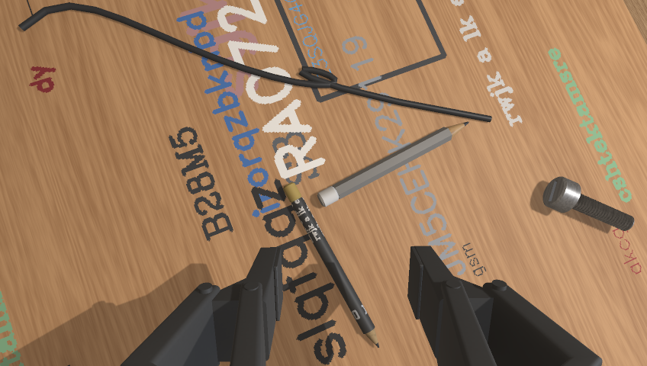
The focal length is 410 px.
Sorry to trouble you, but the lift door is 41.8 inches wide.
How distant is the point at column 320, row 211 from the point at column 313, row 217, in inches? 0.3
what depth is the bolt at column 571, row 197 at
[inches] 8.8
